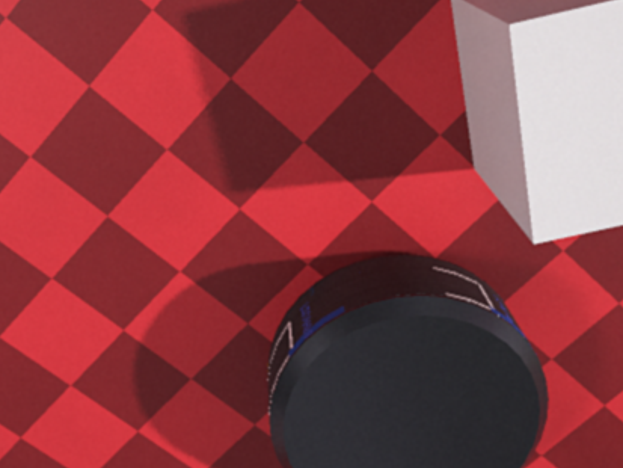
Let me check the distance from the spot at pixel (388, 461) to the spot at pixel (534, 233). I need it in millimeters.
91
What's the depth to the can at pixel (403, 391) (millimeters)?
230
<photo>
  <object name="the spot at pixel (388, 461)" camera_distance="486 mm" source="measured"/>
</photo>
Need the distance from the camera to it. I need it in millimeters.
486
